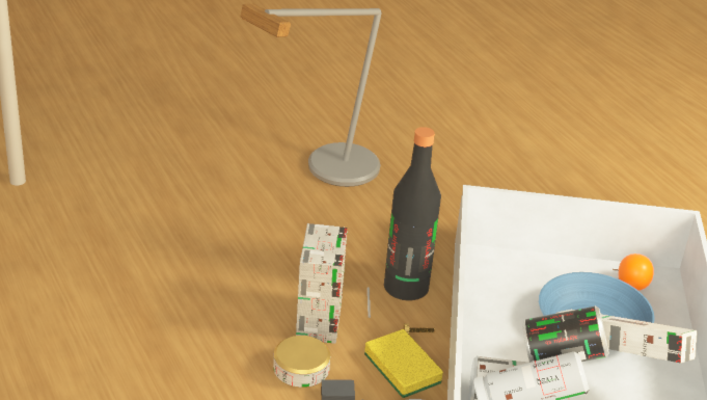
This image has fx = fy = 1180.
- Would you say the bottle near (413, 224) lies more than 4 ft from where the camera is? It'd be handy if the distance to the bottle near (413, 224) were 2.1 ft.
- Yes
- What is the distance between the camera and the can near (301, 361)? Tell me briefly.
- Its depth is about 5.8 ft.
